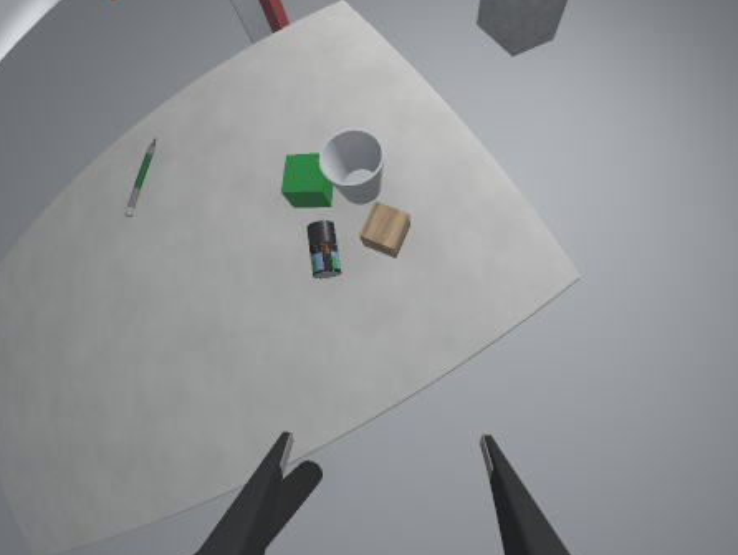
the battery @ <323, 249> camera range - 418 mm
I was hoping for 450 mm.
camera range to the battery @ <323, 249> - 418 mm
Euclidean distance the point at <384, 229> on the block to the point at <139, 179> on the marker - 406 mm
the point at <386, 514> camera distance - 1068 mm
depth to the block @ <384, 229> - 404 mm
